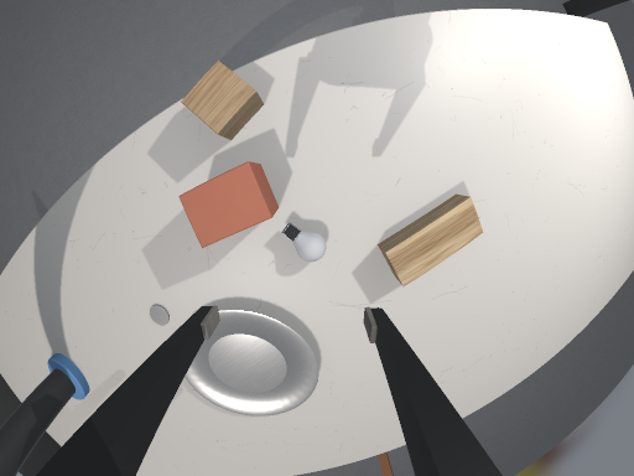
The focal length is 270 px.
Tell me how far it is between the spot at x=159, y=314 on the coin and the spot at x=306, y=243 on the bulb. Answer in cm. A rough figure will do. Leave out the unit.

18

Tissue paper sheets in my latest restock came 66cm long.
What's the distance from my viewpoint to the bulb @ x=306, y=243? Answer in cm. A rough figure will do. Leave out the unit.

21

